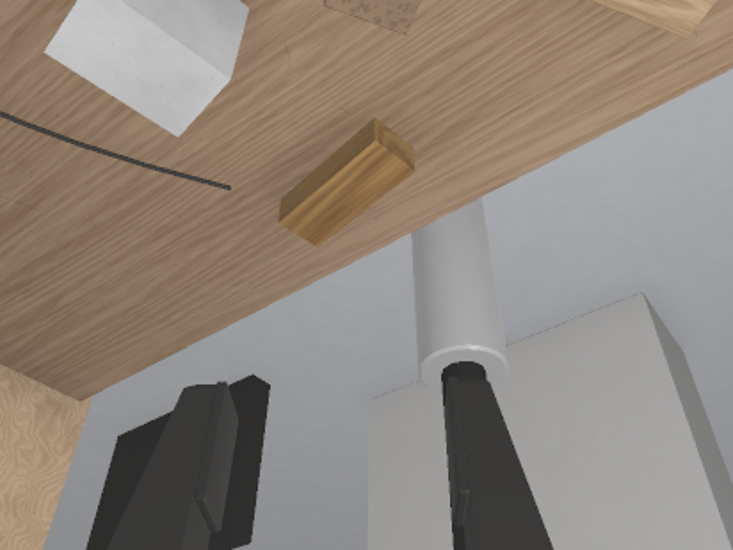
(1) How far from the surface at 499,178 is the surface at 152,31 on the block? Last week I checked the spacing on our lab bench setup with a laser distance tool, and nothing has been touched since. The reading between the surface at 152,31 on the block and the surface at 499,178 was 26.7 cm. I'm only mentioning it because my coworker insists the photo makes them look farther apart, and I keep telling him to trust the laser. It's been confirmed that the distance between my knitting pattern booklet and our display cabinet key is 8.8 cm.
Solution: 26.7 cm.
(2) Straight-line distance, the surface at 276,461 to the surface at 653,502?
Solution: 137.4 cm.
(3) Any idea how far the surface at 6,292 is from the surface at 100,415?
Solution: 167.9 cm.
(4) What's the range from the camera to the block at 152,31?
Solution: 33 cm.
